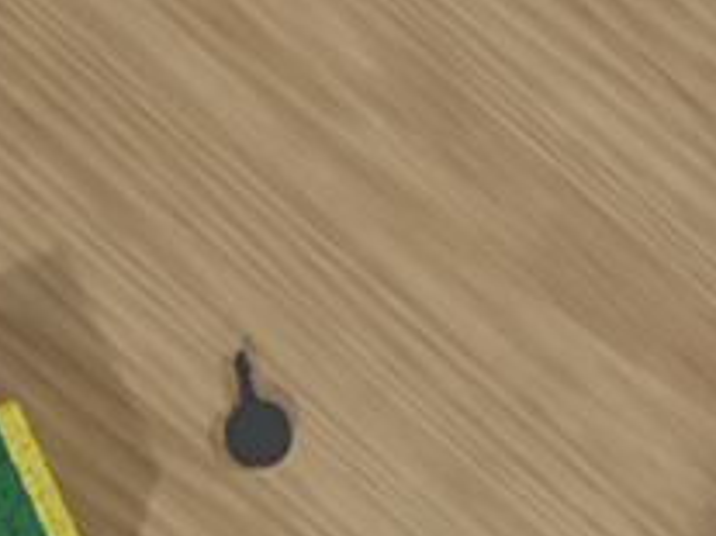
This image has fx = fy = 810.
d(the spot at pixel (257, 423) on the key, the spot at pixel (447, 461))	2.9 inches
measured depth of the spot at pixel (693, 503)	12.4 inches
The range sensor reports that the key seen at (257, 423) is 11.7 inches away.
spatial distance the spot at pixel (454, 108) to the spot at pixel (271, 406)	5.1 inches
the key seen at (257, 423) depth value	11.7 inches
